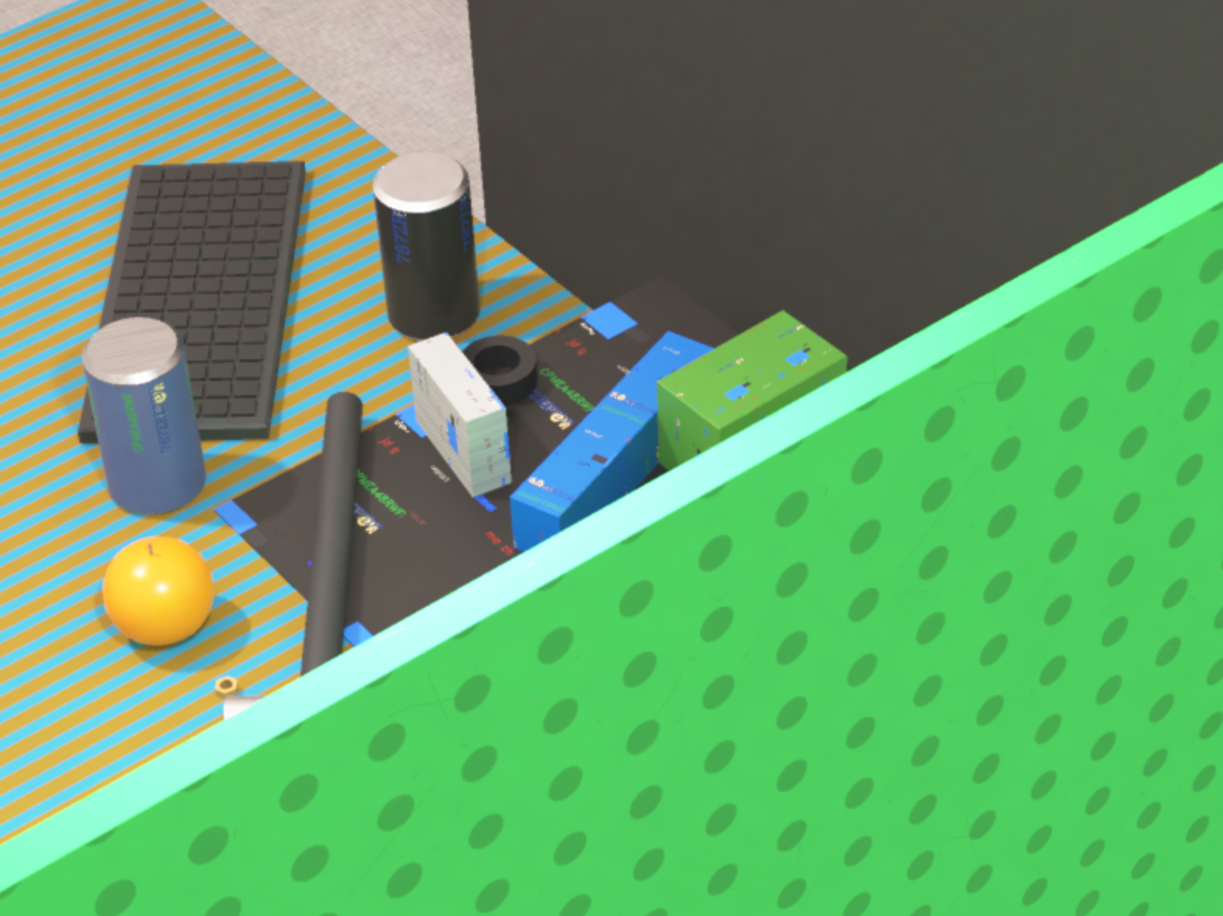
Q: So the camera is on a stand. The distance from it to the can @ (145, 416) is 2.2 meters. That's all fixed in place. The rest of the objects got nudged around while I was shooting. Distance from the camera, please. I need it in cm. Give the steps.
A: Depth ~ 220.0 cm (given)
No estimate is needed, so the answer is 220.0 cm.
